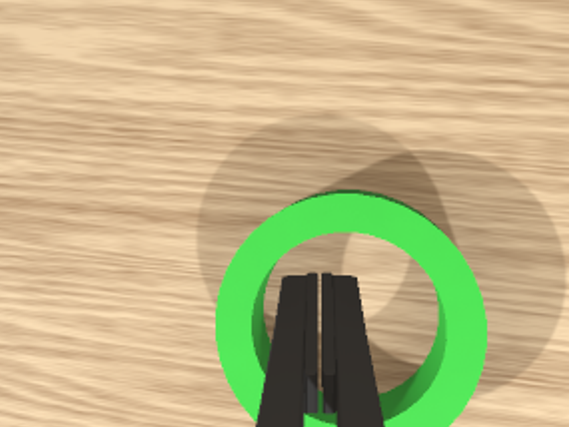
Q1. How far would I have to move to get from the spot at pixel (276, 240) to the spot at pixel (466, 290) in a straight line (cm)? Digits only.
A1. 7.5

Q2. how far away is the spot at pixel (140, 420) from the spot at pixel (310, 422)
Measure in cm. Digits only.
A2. 8.6

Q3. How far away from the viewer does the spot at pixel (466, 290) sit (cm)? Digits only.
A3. 20

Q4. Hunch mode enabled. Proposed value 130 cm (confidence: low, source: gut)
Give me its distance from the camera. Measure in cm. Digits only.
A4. 20

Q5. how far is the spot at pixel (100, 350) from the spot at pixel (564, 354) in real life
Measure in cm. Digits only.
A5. 20.3

